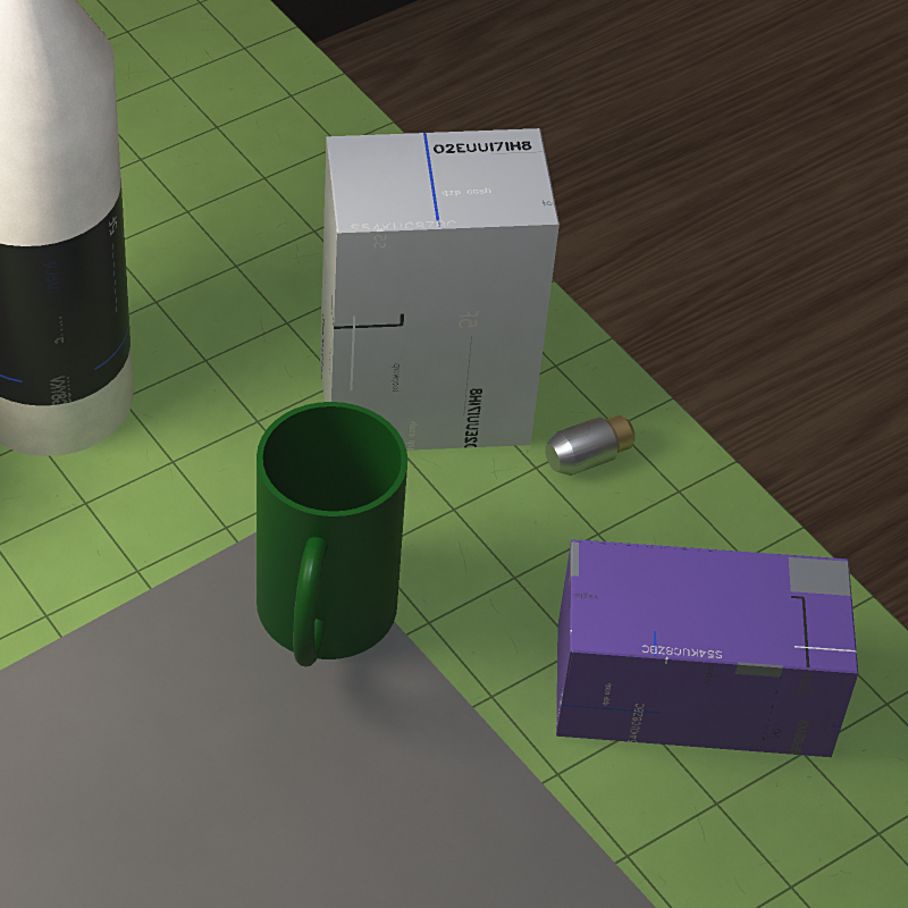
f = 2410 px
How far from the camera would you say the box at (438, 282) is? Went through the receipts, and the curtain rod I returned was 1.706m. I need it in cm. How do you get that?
Physical size ≈ 11.3 cm
Opposite edges: (323, 285), (550, 291)
Size in the image = √((550 - 323)² + (291 - 285)²) = 227 px
Distance from the camera = focal length × physical size / size in the image = 2410 × 11.3 / 227 = 120.0 cm
